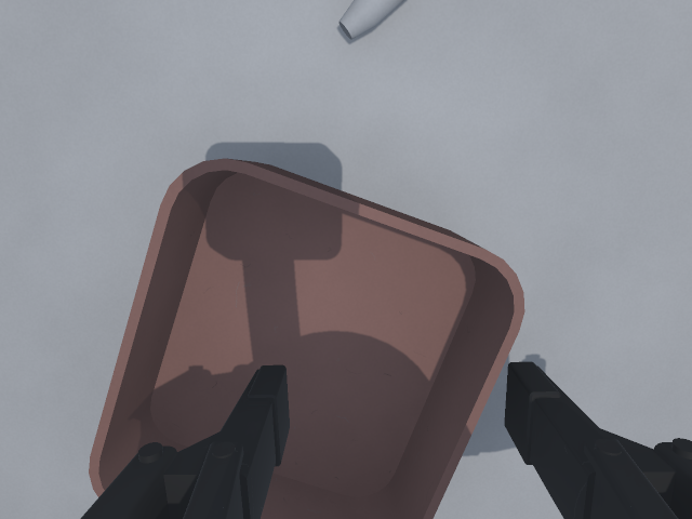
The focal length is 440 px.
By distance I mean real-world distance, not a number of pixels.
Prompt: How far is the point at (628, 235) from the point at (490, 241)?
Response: around 1.7 in

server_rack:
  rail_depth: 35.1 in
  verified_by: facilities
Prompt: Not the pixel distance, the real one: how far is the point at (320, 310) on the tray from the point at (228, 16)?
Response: around 3.5 in

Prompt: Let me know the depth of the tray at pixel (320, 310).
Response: around 5.4 in

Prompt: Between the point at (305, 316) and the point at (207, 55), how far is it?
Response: around 3.2 in

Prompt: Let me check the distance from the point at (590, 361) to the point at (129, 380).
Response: around 5.5 in

